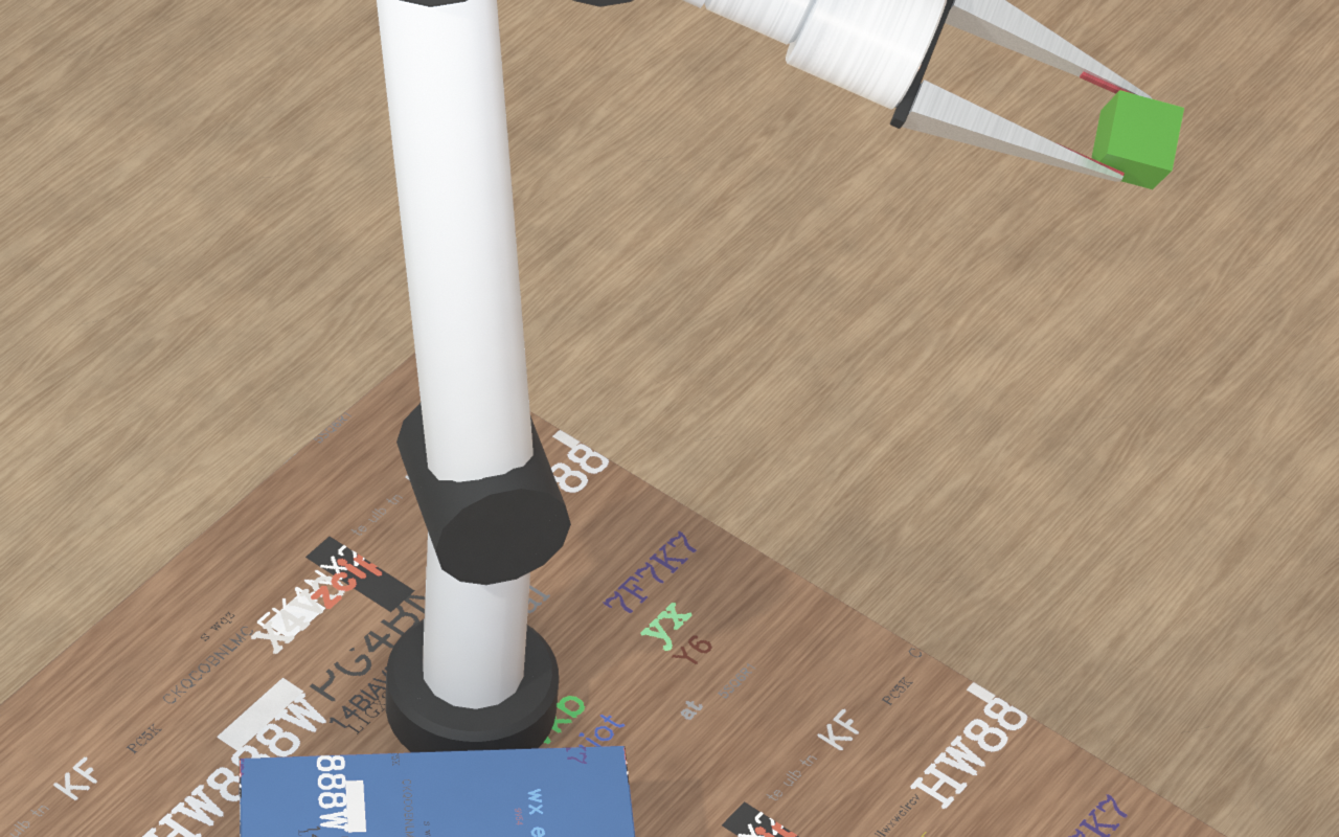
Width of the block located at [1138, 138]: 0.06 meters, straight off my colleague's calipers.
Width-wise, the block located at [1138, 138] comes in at 0.06 meters.
